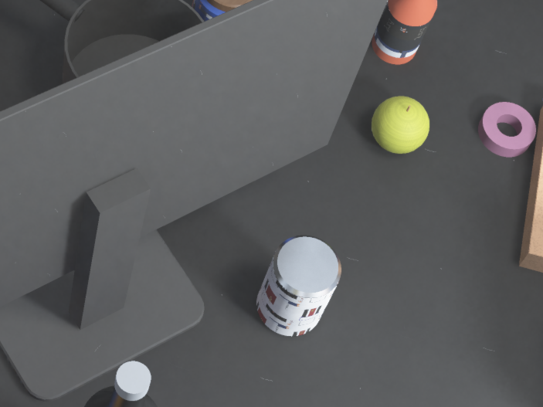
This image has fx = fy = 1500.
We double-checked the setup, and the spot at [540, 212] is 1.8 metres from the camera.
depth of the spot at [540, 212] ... 1.8 metres
